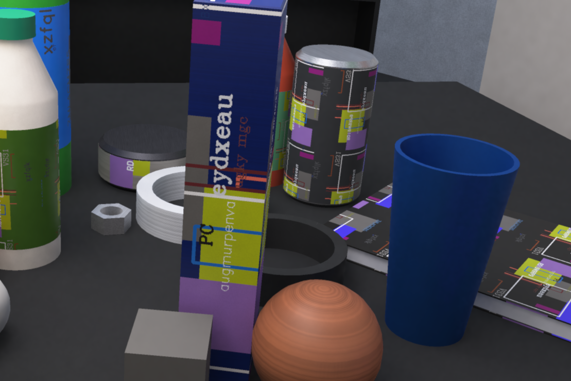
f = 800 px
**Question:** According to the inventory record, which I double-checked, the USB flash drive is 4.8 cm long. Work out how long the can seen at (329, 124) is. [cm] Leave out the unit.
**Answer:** 13.2

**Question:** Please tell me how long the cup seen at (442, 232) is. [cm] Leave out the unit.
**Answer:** 12.6

